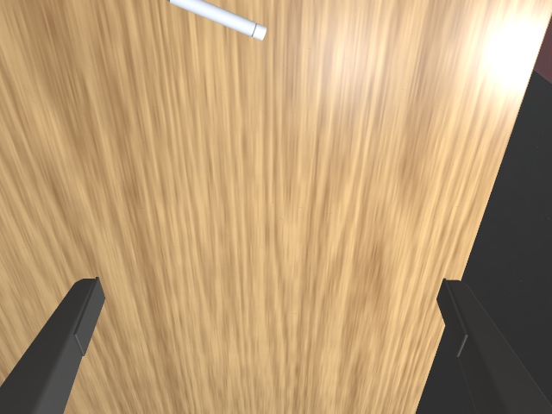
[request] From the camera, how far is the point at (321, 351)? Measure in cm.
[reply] 59.4 cm
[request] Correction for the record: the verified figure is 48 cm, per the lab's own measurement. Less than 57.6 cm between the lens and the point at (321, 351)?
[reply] yep
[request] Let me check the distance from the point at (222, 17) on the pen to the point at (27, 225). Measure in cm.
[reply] 23 cm
